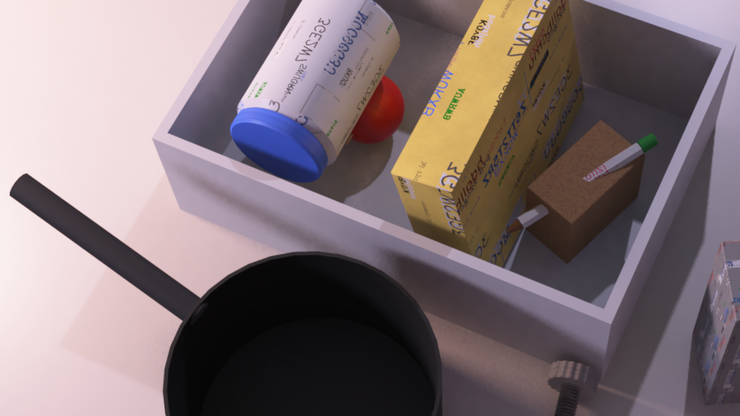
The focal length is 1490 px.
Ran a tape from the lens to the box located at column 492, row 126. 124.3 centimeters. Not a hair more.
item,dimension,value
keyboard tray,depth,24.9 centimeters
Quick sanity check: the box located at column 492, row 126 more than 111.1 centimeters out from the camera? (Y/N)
Y
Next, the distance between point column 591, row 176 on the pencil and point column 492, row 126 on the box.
13 centimeters
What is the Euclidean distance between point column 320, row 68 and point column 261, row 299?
20.9 centimeters
